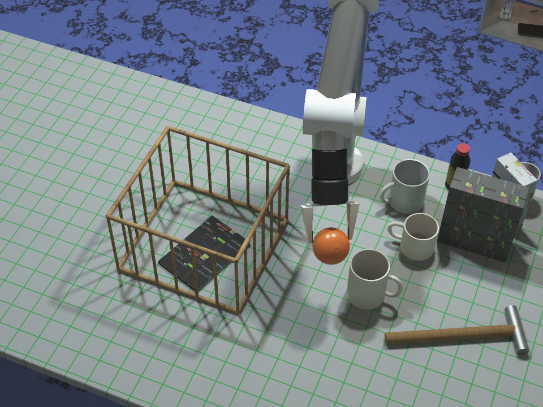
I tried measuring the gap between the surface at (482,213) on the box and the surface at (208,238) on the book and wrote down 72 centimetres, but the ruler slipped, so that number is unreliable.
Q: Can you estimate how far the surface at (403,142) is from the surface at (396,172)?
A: Roughly 130 centimetres in a straight line.
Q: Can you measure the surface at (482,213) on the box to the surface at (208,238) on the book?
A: That's roughly 63 centimetres.
